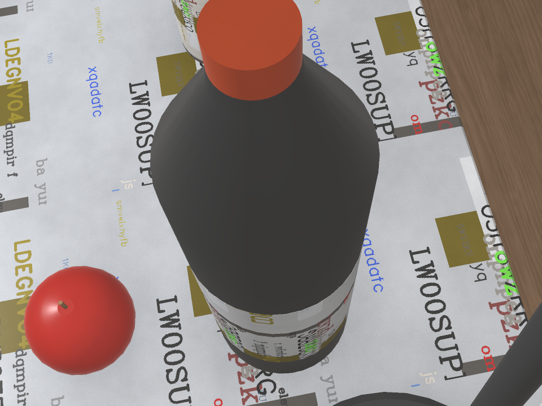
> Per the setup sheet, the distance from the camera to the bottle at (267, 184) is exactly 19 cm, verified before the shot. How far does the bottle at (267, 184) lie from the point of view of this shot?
19 cm
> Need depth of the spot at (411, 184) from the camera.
41.9 cm
